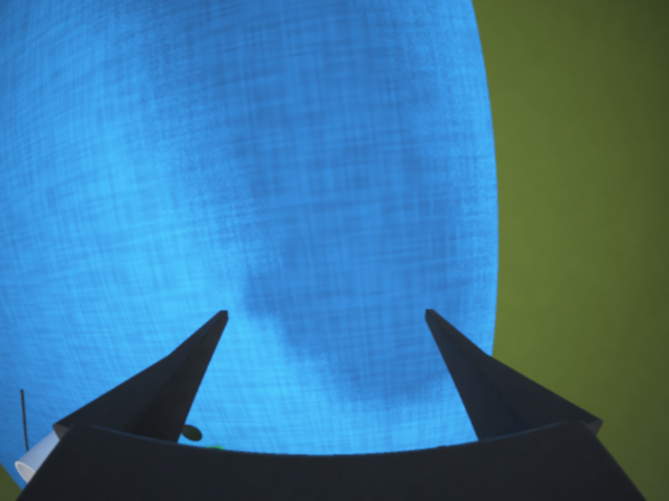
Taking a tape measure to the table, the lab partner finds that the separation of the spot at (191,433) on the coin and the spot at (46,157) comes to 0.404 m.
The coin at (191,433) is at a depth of 0.387 m.
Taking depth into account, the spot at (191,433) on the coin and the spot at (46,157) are 0.404 m apart.
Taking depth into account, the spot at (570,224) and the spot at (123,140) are 1.709 m apart.
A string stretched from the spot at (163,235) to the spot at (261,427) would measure 0.263 m.
